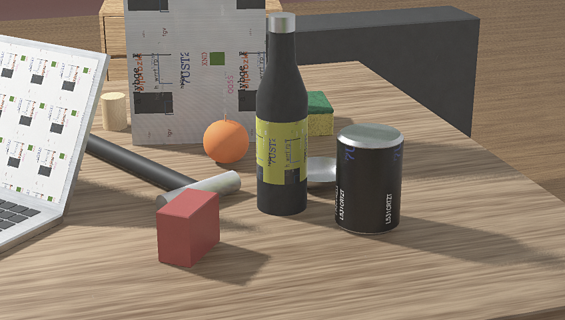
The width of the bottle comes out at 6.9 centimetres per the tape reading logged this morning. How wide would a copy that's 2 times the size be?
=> 13.8 centimetres
